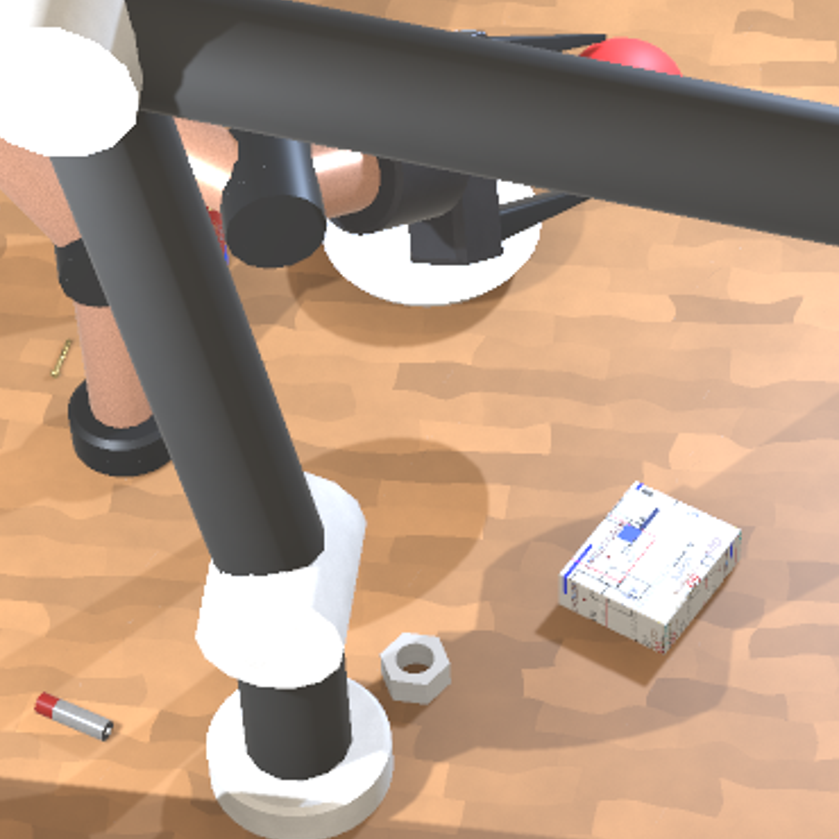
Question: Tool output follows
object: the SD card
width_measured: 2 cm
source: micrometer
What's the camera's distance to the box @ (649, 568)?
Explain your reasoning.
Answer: Physical size: about 8.5 cm
Opposite edges: (599, 527), (700, 607)
Apparent size = sqrt((700 - 599)^2 + (607 - 527)^2) = 129 px
Focal length: about 3860 px
Distance = focal length * physical size / apparent size = 3860 * 8.5 / 129 = 254.3 cm
